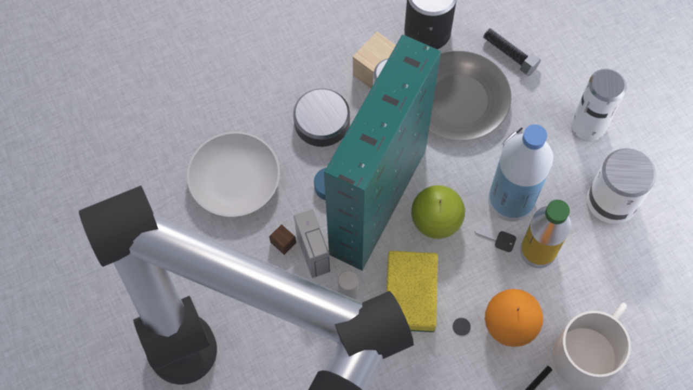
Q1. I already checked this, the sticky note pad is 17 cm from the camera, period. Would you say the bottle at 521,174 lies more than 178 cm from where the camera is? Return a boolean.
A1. false

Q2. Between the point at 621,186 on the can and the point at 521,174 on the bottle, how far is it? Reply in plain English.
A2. About 15 cm, straight-line.

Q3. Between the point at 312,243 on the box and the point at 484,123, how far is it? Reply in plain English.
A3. The distance is about 34 cm.

